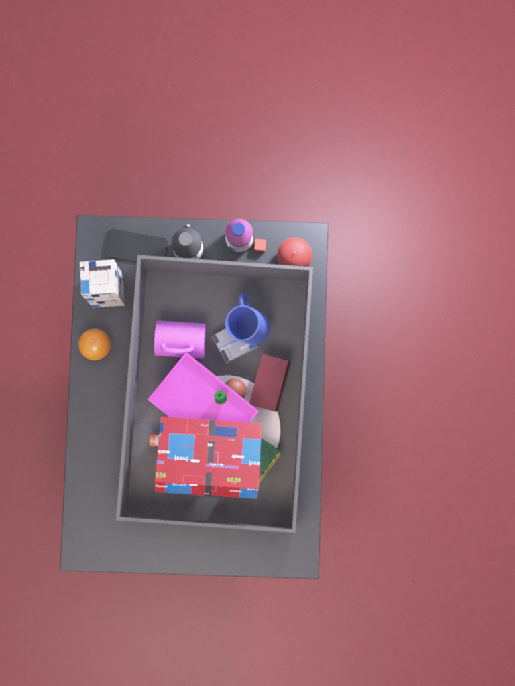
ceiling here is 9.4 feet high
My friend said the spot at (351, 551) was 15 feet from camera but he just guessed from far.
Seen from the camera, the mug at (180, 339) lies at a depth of 10.1 feet.
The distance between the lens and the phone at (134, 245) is 10.4 feet.
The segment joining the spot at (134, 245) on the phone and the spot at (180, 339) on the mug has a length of 0.9 feet.
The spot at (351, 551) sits 12.2 feet from the camera.
